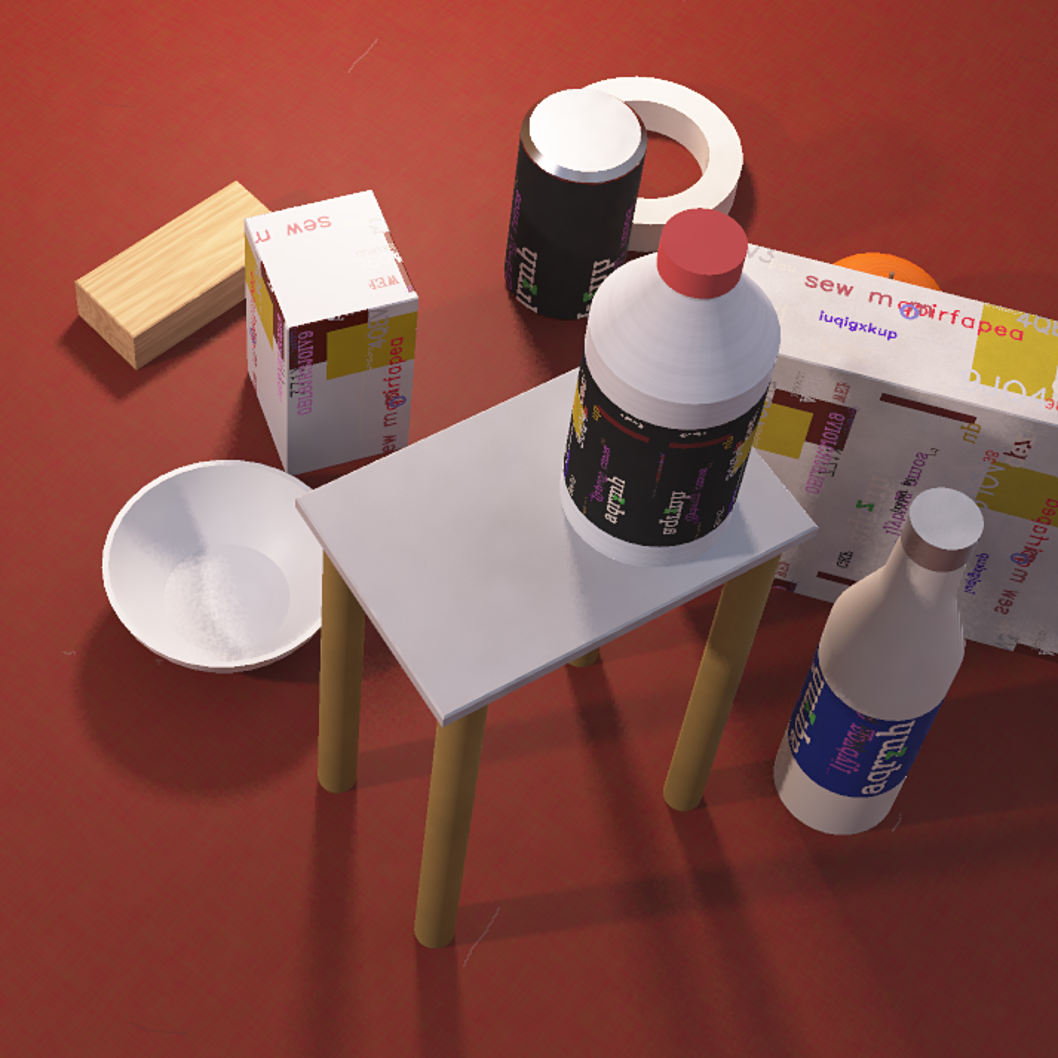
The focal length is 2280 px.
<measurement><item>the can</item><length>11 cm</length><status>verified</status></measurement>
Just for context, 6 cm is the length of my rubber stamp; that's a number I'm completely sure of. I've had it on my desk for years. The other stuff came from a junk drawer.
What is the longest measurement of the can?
11 cm

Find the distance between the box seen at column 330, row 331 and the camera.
Approximately 92 cm

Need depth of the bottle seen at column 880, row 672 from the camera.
Approximately 81.3 cm

